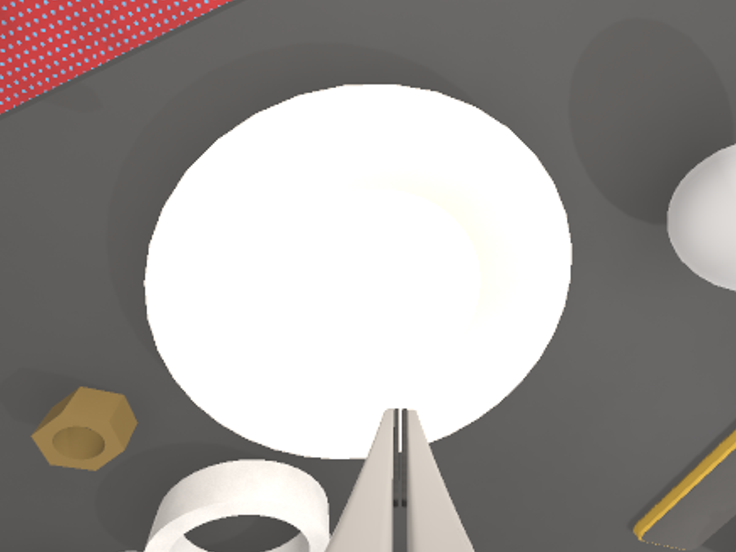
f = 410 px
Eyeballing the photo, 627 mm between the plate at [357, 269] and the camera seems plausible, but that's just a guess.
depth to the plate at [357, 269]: 186 mm
